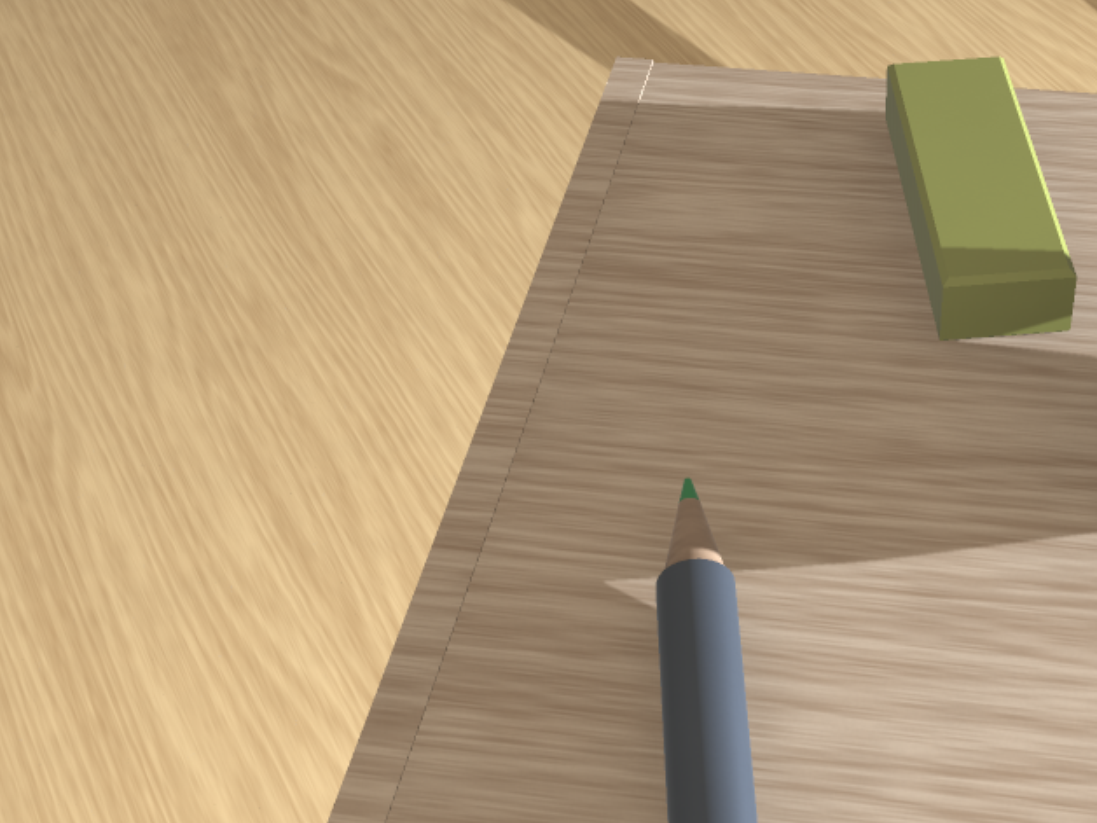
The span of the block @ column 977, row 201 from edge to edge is 30 millimetres.
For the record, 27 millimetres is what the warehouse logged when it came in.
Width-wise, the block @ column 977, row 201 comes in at 27 millimetres.
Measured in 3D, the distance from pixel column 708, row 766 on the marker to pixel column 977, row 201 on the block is 138 millimetres.
